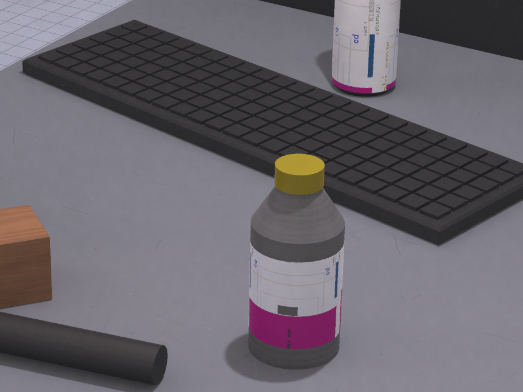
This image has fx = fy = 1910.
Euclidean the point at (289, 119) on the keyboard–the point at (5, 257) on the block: 32.7 cm
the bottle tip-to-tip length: 13.5 cm
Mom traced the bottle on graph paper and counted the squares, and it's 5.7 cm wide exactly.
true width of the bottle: 5.7 cm
